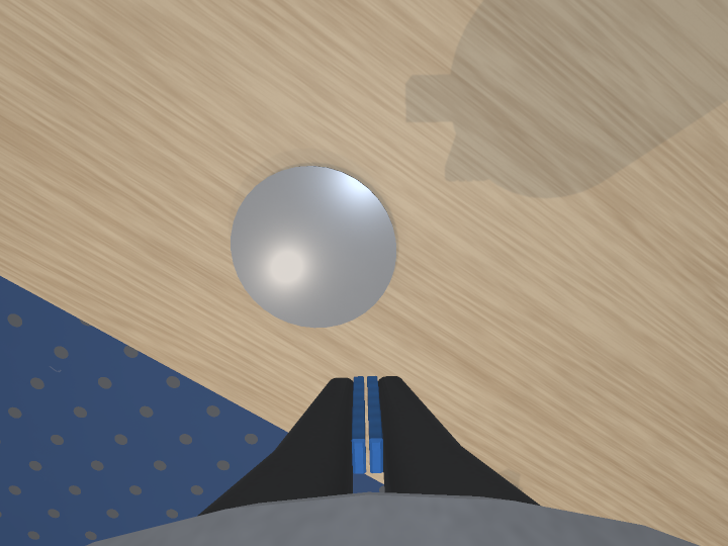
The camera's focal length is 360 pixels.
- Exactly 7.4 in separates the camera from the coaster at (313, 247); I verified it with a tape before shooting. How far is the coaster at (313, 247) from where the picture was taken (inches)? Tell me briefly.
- According to the information above, 7.4 in.
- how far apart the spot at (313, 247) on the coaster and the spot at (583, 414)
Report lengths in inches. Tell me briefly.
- Straight line: 7.5 in.
